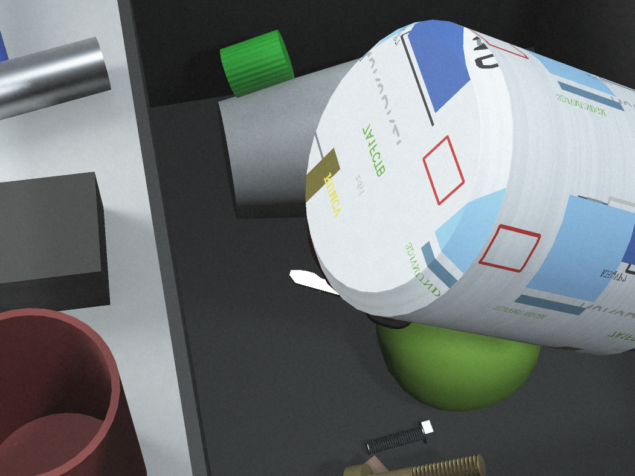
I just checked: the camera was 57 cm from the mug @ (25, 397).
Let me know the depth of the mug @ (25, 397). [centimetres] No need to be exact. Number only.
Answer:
57
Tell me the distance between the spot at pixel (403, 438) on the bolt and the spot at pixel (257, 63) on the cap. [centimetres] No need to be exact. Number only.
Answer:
17
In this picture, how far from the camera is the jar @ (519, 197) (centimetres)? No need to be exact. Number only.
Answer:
37
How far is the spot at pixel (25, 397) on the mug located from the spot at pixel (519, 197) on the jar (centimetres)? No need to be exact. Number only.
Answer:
28
